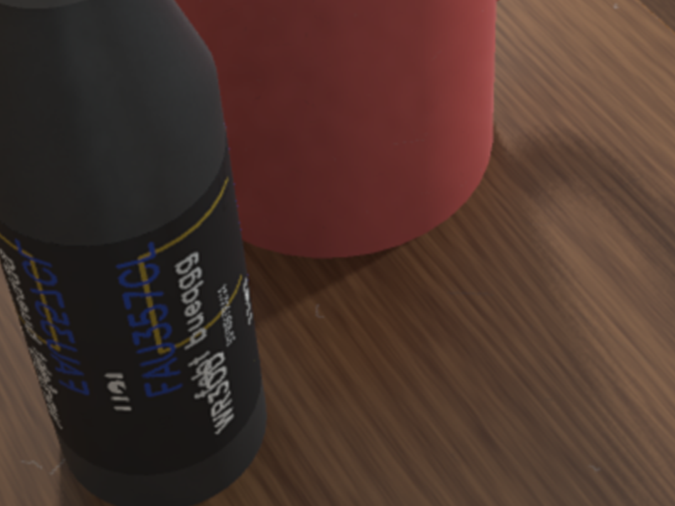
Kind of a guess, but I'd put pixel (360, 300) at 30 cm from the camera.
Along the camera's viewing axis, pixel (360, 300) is 38.9 cm out.
